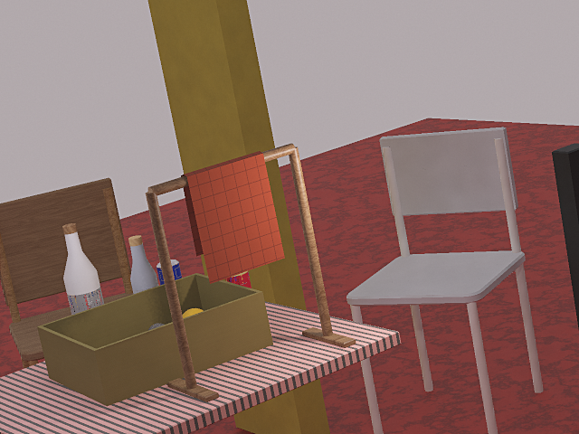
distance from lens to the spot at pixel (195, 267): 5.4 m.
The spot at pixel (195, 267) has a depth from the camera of 5.4 m.
